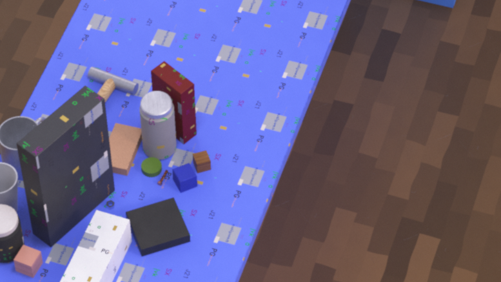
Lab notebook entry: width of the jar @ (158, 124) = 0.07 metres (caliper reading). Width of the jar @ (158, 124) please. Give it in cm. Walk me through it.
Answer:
Actual size = 7.0 cm (as stated)
No estimate is needed, so the answer is 7.0 cm.
